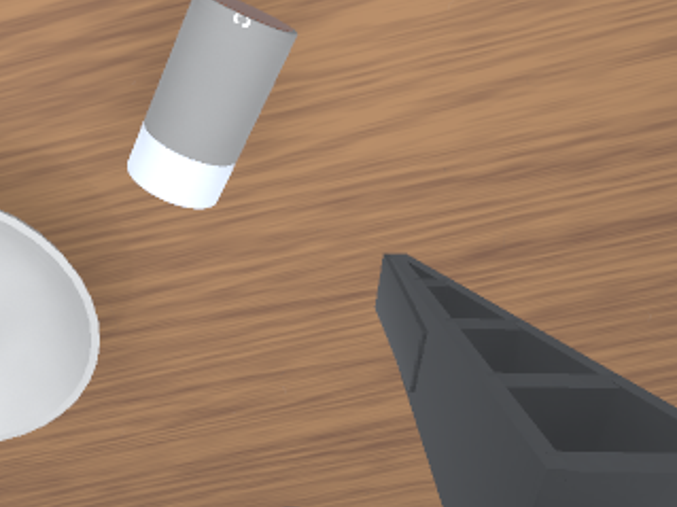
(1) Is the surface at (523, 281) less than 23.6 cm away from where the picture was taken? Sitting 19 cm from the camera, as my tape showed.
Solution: yes
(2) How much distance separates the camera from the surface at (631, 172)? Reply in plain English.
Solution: Depth: 17.7 cm.
